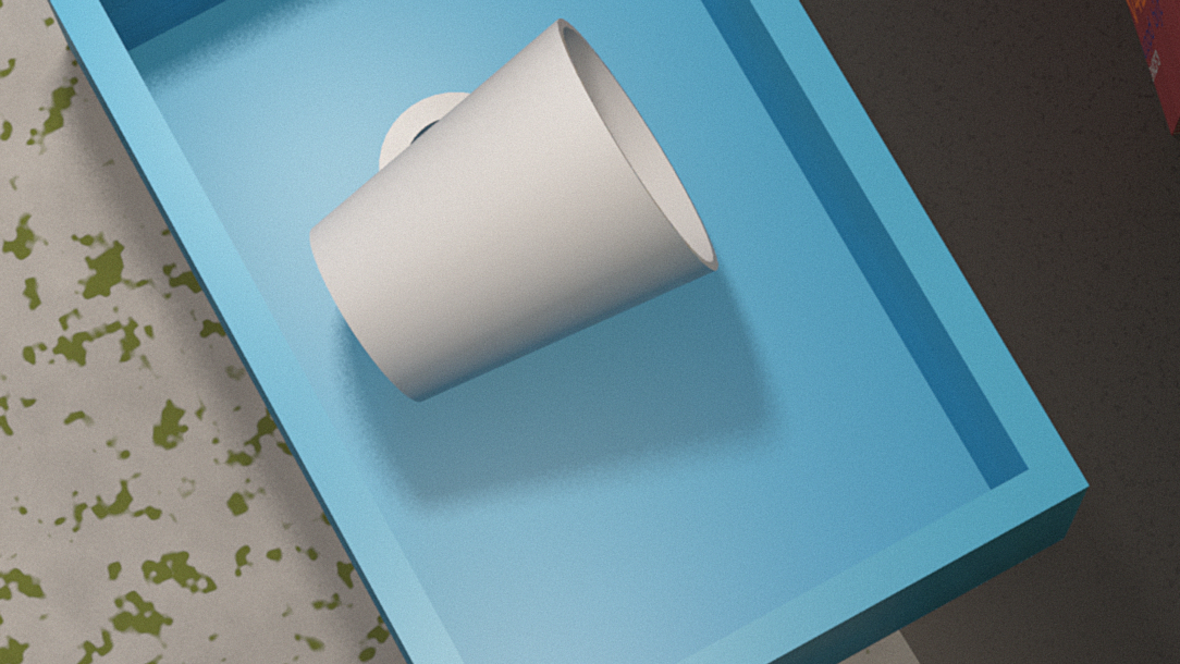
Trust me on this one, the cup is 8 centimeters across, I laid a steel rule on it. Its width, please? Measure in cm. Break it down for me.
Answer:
Actual span = 8.0 cm (given)
No estimate is needed, so the answer is 8.0 cm.
